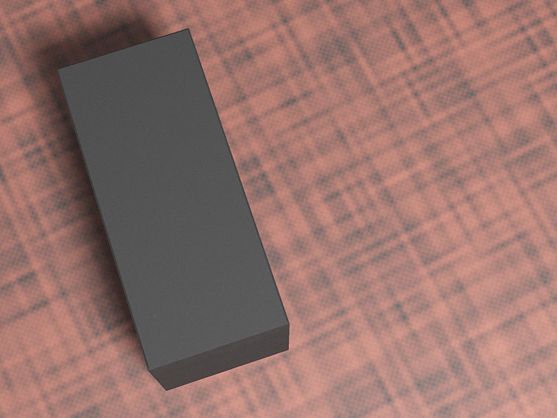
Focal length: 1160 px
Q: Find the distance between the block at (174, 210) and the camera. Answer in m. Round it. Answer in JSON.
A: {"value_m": 0.33}
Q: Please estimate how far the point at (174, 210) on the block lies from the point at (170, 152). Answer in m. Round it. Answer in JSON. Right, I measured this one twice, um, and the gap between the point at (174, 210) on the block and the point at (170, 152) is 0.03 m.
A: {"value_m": 0.03}
